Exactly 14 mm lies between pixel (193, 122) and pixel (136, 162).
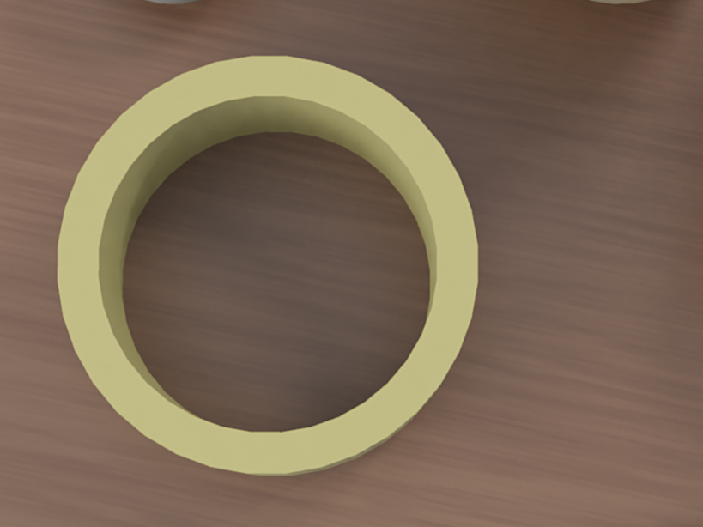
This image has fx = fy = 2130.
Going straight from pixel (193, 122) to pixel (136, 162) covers 14 mm.
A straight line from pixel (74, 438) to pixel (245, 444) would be 52 mm long.
